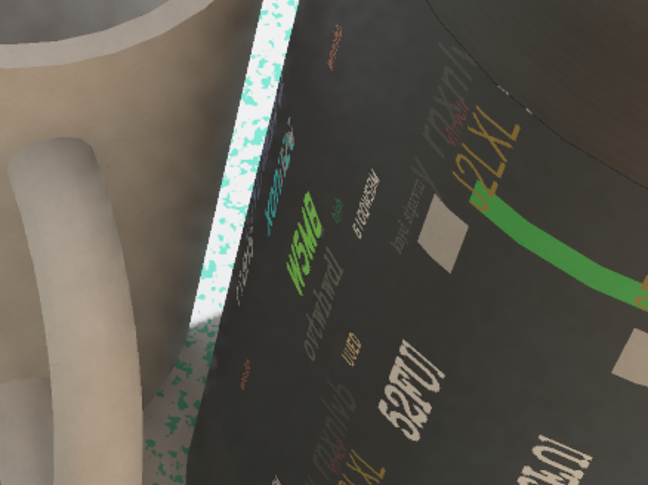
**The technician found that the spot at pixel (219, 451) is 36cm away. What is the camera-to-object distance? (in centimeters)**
36

